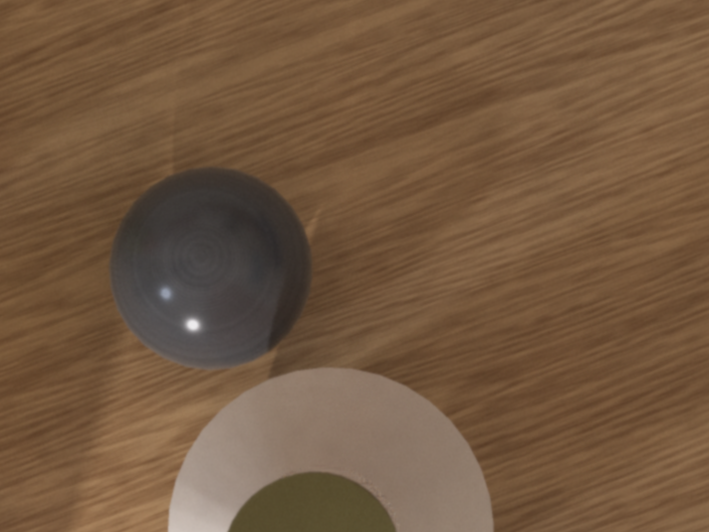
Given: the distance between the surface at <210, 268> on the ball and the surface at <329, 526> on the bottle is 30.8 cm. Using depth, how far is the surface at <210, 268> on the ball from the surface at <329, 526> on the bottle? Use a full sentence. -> From the surface at <210, 268> on the ball to the surface at <329, 526> on the bottle it is 30.8 cm.
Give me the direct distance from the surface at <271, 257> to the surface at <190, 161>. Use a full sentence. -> A string stretched from the surface at <271, 257> to the surface at <190, 161> would measure 9.7 cm.
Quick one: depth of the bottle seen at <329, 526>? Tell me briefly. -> The bottle seen at <329, 526> sits 34.7 cm from the camera.
